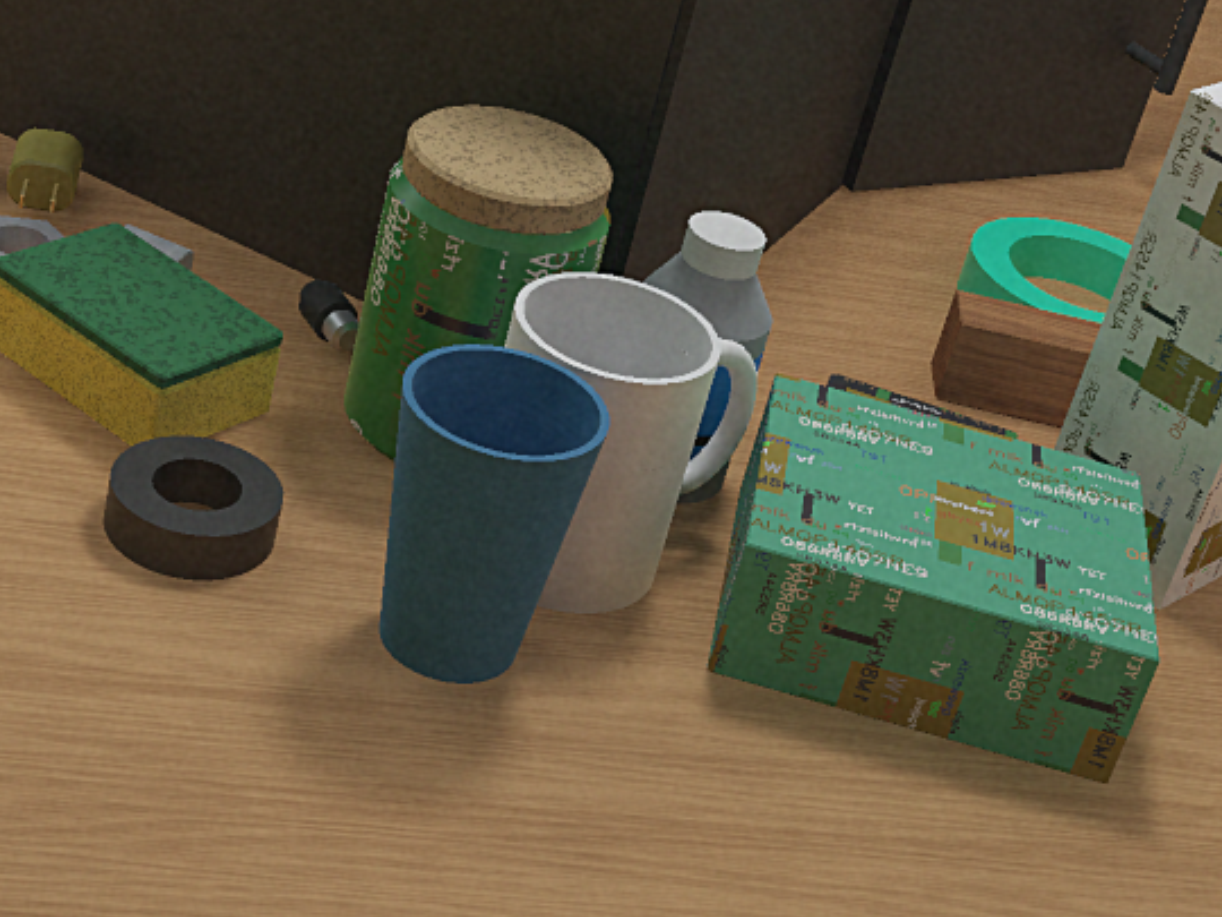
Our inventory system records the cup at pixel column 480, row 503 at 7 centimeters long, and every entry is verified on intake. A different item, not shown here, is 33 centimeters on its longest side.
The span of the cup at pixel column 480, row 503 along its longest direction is 7 centimeters.
